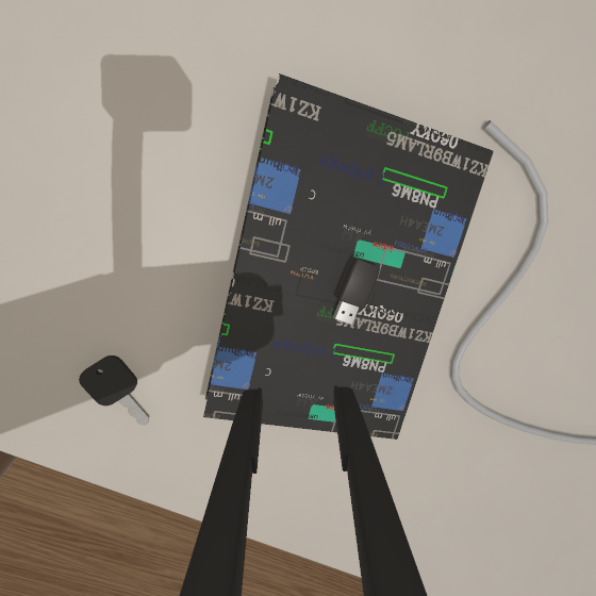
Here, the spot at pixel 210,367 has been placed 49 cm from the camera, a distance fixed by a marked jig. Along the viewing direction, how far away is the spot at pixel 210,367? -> 49 cm
